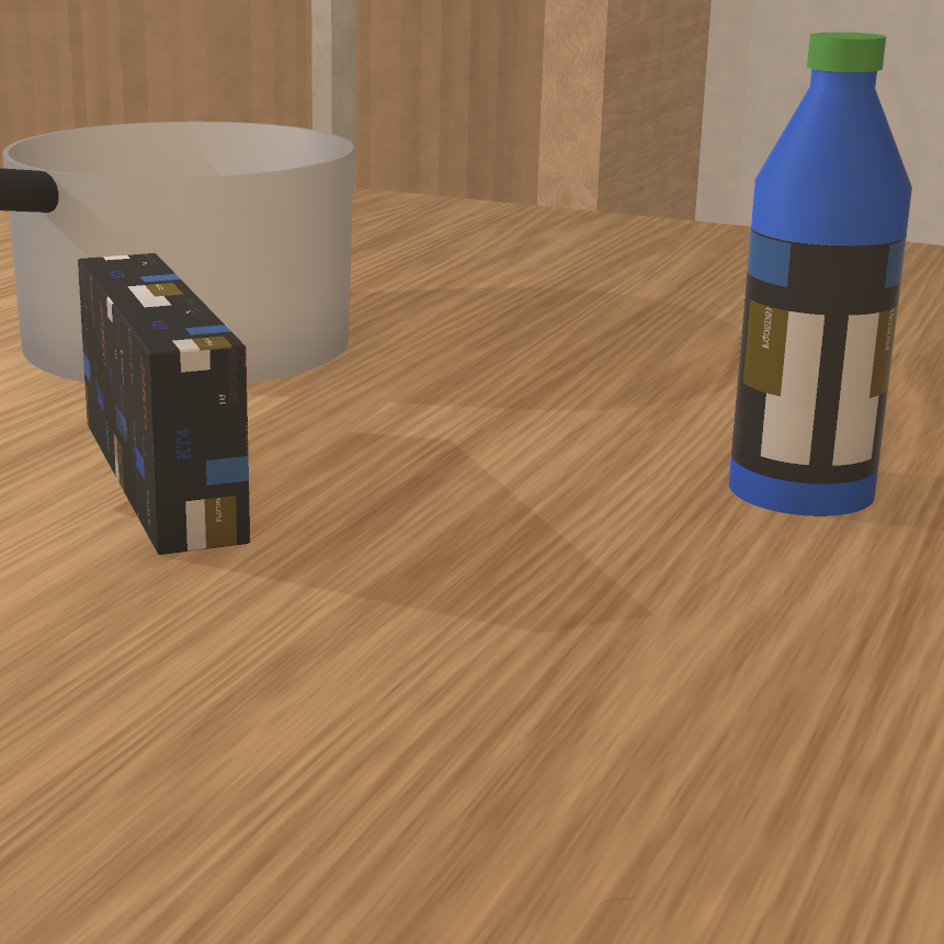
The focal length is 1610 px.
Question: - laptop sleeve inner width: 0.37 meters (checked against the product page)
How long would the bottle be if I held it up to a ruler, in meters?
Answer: approximately 0.203 meters

